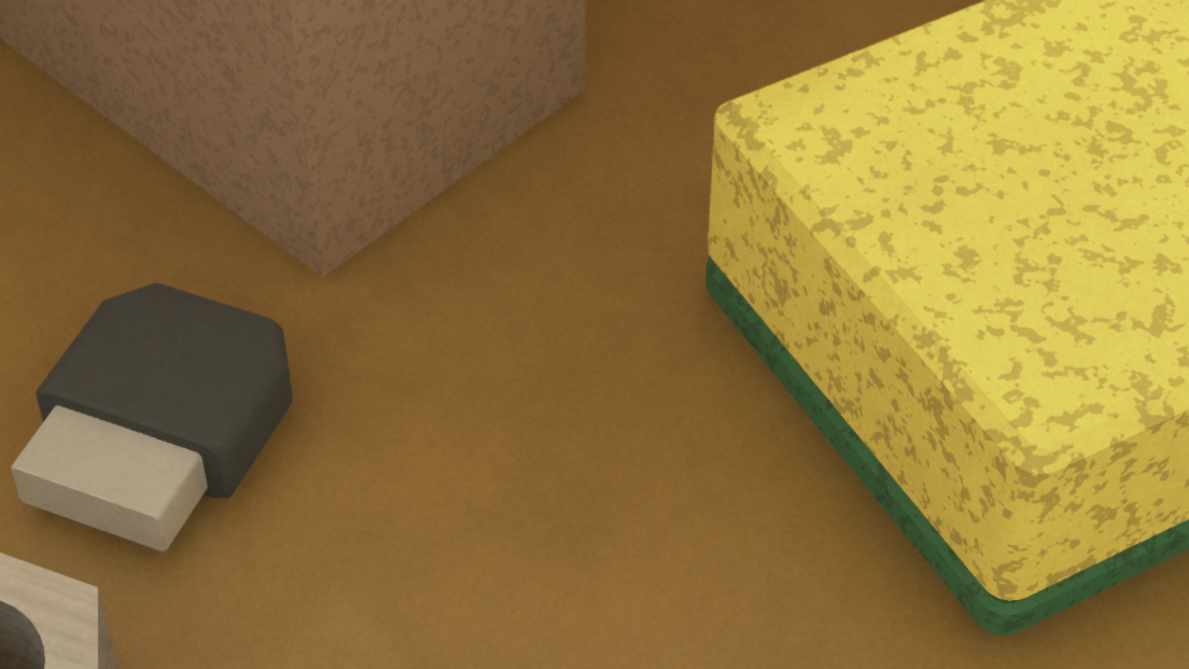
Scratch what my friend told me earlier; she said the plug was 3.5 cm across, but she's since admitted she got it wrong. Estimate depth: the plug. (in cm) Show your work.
Actual size ≈ 2.8 cm
Opposite edges: (47, 375), (260, 450)
Apparent size = sqrt((260 - 47)^2 + (450 - 375)^2) = 226 px
Focal length ≈ 2370 px
Depth = focal length * actual size / apparent size = 2370 * 2.8 / 226 = 29.4 cm
